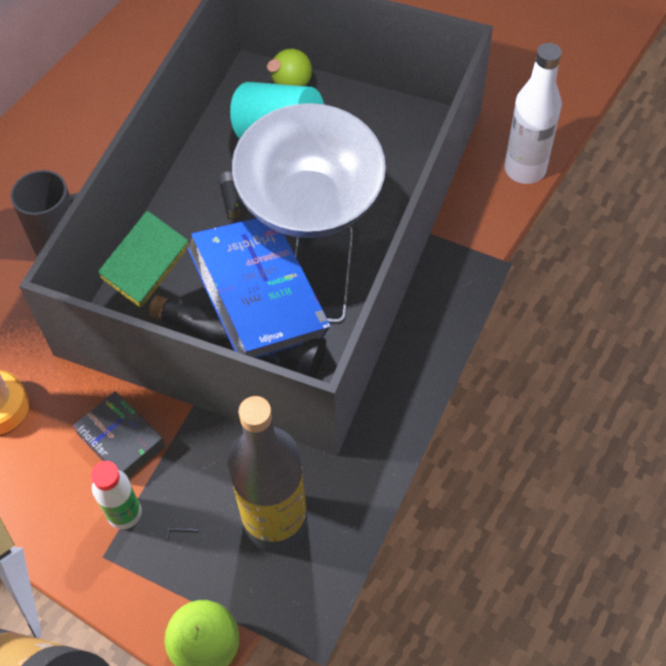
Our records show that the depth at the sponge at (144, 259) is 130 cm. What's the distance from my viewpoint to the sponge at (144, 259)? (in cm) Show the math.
Depth ≈ 130.0 cm, as given
There's nothing to calculate: the depth is 130.0 cm.
